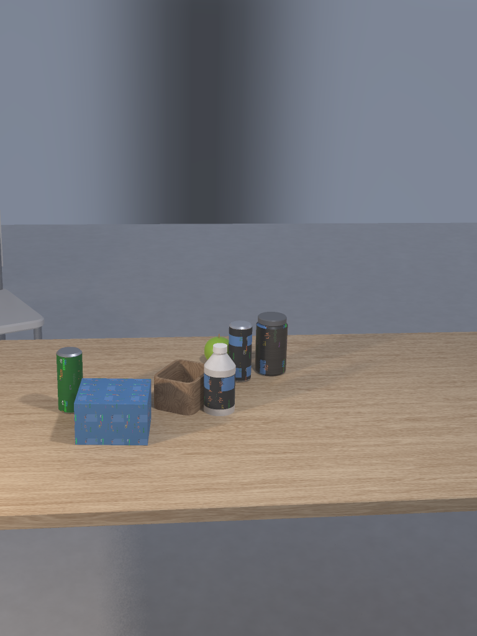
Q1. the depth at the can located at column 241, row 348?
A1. 2.25 meters

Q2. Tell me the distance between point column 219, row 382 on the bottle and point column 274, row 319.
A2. 0.27 meters

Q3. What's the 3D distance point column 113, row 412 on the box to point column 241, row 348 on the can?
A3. 0.42 meters

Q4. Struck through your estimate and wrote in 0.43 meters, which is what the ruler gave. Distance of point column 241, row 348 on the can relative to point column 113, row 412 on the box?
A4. 0.43 meters

